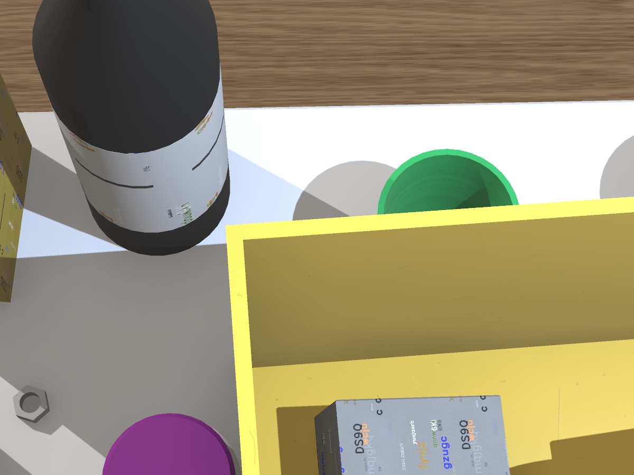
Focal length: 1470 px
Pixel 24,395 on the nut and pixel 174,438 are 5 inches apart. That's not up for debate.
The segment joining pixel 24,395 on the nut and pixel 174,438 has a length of 5 inches.
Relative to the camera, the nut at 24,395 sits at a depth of 24 inches.
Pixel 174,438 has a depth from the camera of 20 inches.
